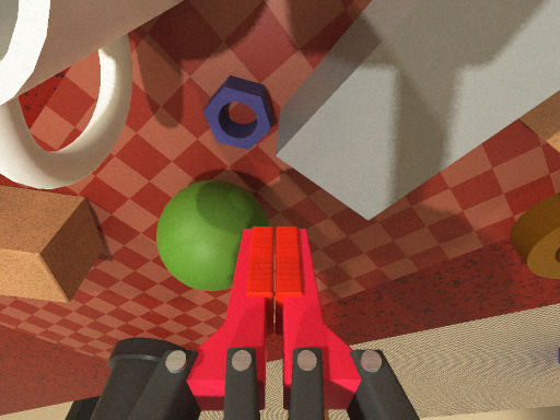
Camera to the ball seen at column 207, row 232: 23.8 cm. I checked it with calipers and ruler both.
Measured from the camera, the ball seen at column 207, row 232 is 23.8 cm away.
